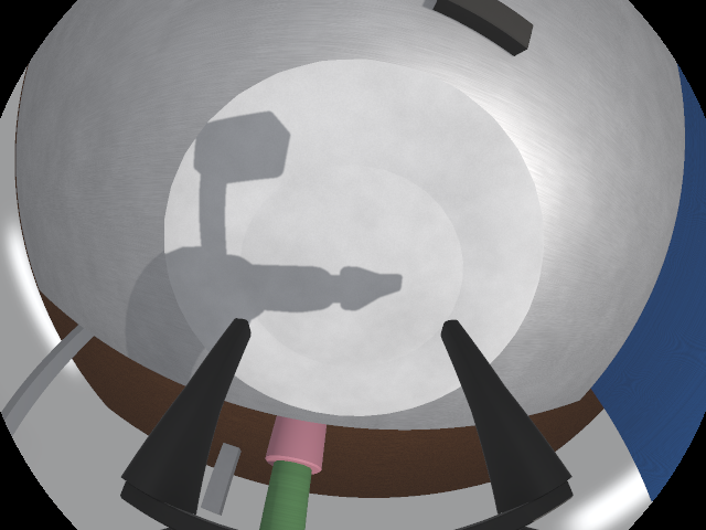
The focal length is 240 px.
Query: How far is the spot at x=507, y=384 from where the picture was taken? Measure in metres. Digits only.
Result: 0.199
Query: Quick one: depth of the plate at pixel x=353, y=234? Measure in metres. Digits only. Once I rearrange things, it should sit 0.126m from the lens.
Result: 0.133
